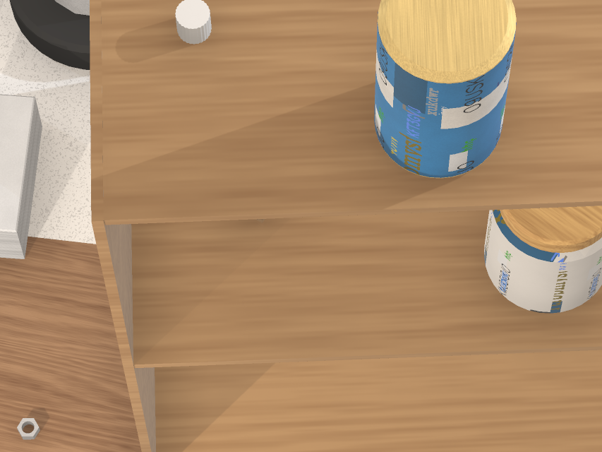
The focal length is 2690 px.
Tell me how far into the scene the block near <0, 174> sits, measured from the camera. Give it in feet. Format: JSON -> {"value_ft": 6}
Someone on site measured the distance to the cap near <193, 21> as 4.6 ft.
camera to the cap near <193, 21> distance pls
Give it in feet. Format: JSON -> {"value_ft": 4.6}
